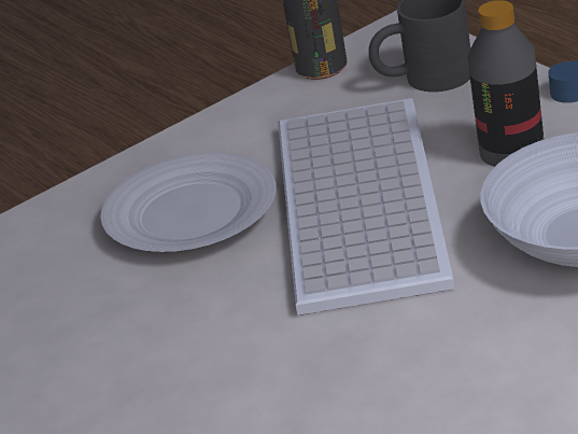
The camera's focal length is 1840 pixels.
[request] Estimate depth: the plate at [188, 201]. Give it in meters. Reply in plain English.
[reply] 1.67 m, roughly.
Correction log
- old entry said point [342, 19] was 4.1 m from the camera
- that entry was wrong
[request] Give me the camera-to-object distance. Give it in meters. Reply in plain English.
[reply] That's 3.82 m.
